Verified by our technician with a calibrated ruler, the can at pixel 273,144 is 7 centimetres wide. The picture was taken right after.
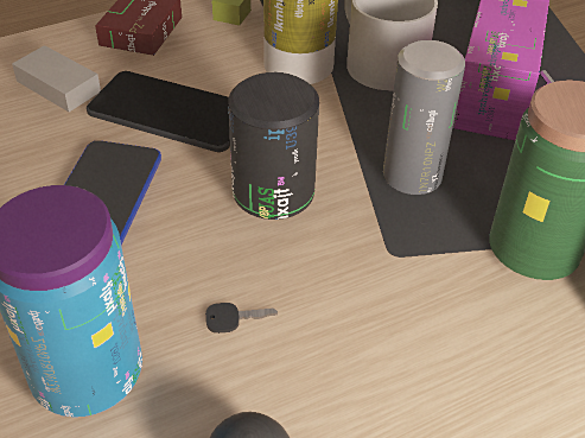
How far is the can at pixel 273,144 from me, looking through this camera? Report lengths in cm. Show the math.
Physical span ≈ 7.0 cm (from the question)
Edge pixels: (230, 146), (316, 146)
Span in the image = 316 - 230 = 86 px
Focal length ≈ 770 px
Distance from the camera = focal length * physical span / span in the image = 770 * 7.0 / 86 = 62.7 cm
